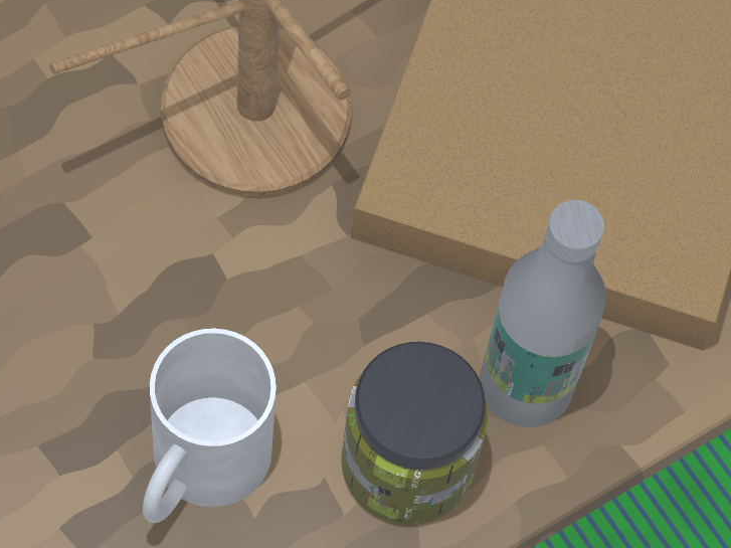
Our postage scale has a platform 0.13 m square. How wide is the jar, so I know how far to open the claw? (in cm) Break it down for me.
Depth ≈ 139.9 cm
Endpoints: (347, 416), (479, 449)
Span in pixels = √((479 − 347)² + (449 − 416)²) = 136 px
Focal length ≈ 2380 px
Actual span = depth × span in pixels / focal length = 139.9 × 136 / 2380 = 8.0 cm
